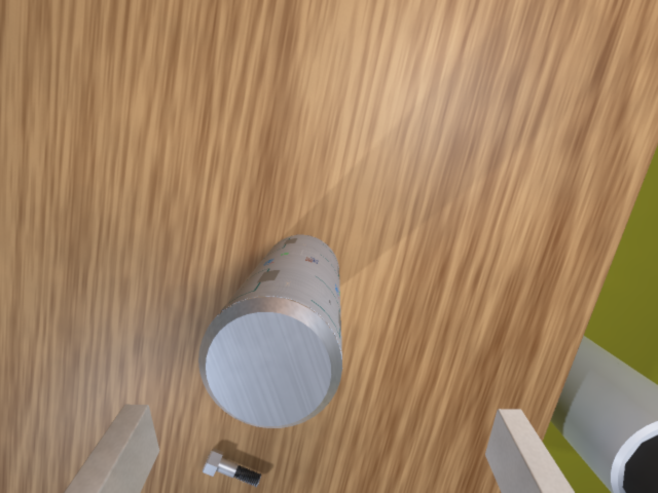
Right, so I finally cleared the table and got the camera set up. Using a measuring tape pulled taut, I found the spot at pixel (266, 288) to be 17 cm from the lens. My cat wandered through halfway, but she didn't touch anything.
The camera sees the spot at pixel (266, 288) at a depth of 17 cm.
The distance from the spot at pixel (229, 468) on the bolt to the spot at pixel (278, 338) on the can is 27 cm.
